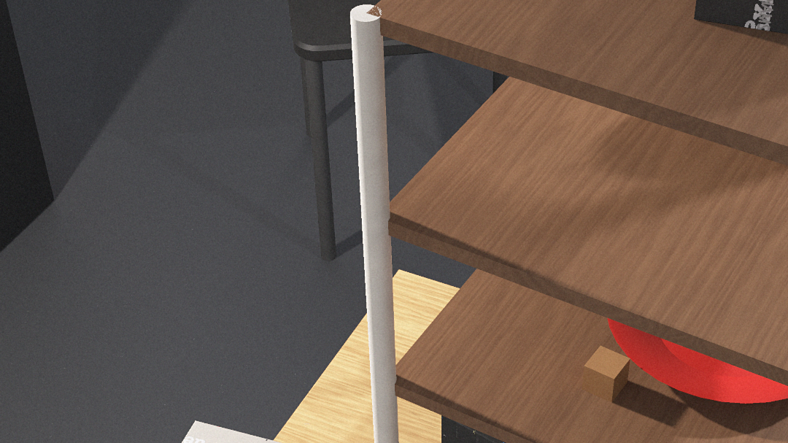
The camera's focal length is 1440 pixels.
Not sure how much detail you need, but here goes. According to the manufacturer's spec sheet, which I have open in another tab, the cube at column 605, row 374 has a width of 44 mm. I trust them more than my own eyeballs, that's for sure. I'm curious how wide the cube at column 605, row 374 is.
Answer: 44 mm
